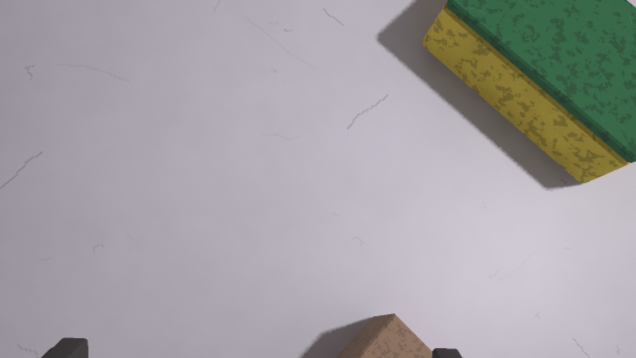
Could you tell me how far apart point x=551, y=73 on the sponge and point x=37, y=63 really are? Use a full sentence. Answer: The straight-line distance between point x=551, y=73 on the sponge and point x=37, y=63 is 228 mm.
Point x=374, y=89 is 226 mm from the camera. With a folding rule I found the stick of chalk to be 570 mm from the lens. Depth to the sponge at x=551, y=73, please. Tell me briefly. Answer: The depth of the sponge at x=551, y=73 is 202 mm.
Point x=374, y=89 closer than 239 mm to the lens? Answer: yes
